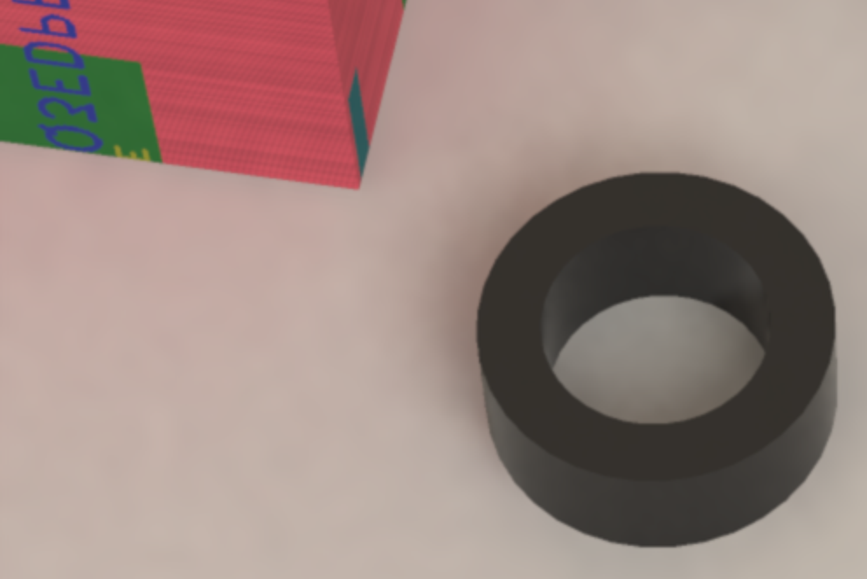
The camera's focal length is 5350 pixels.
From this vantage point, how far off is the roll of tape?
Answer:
757 millimetres
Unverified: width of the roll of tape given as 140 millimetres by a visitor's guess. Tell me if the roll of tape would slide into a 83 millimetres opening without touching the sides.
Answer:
Yes
